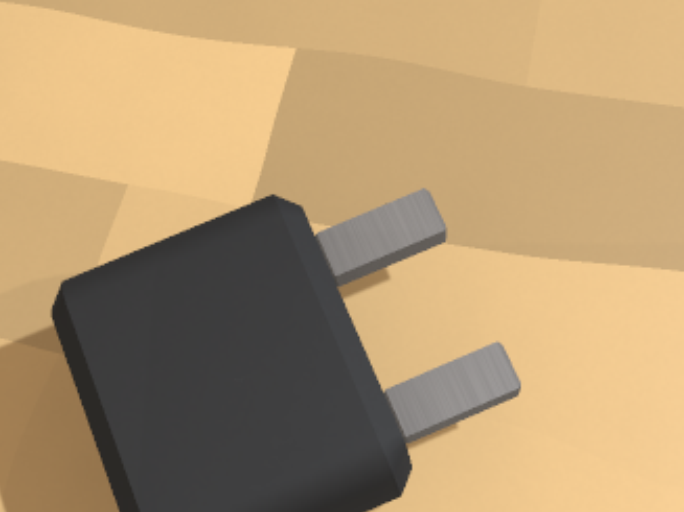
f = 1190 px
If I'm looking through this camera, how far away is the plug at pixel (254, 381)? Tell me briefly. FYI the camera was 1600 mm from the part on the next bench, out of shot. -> 134 mm, roughly.
